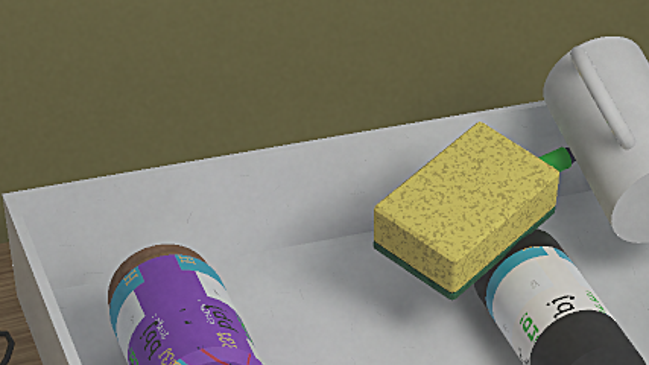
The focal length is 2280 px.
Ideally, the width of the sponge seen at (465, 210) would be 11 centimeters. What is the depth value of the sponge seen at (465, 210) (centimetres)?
About 137 centimeters.
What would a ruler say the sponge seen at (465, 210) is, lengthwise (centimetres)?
11 centimeters end to end.
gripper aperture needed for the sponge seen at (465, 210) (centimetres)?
I'd say 7 centimeters.
